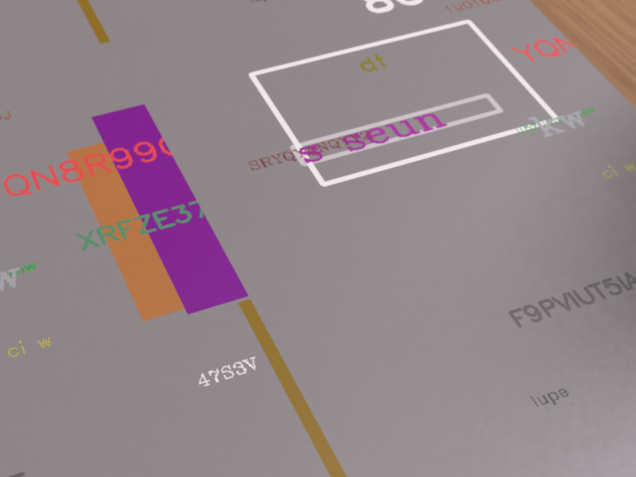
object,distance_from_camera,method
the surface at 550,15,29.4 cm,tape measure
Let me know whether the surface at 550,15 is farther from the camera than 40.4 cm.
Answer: No.
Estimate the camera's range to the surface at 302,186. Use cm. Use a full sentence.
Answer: Measured from the camera, the surface at 302,186 is 19.7 cm away.
